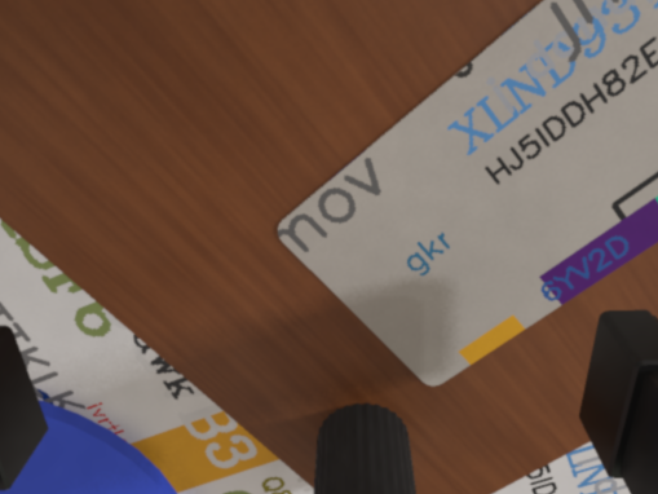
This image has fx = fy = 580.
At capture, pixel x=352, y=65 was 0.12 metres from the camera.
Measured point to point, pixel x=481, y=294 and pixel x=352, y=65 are 0.062 metres apart.
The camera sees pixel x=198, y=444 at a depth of 0.165 metres.
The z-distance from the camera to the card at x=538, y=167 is 0.127 metres.
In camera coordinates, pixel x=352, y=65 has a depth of 0.12 metres.
